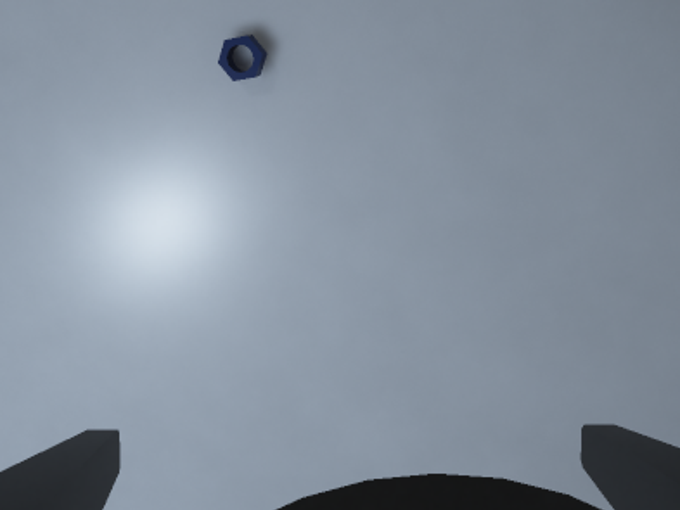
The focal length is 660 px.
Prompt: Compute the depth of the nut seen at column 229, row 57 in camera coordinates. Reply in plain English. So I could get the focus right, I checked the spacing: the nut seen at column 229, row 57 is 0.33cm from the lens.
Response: Roughly 30.9cm. The 0.33cm figure must have the wrong number or unit.

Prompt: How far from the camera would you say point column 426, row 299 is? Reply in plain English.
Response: Somewhere near 34.5cm.

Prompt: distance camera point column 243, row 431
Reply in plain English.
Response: Around 38.7cm.

